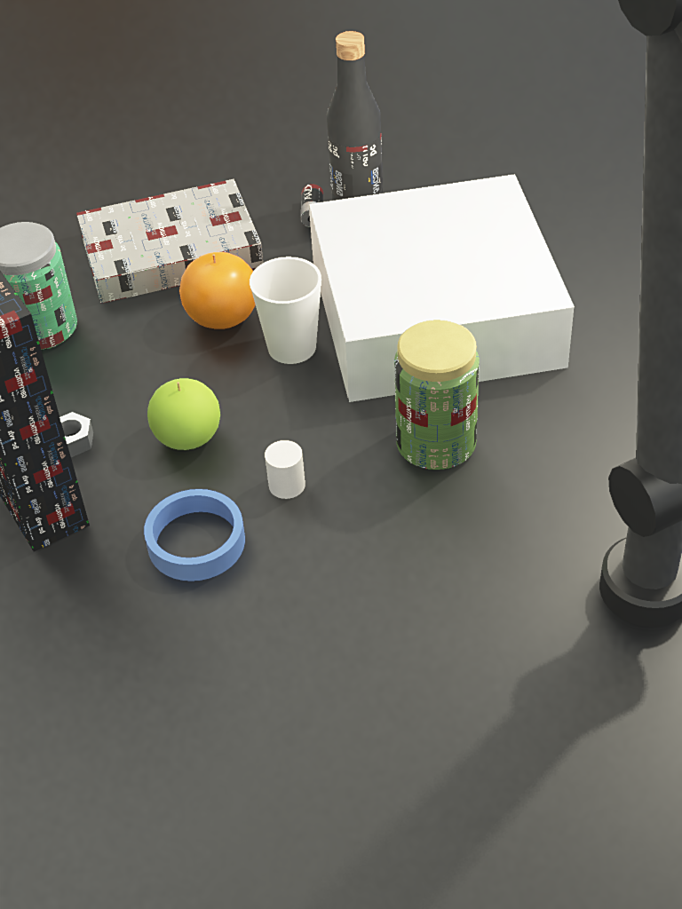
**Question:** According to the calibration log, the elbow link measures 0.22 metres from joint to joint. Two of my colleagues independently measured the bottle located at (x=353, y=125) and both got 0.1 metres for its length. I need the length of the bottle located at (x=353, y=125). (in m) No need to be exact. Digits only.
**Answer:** 0.1

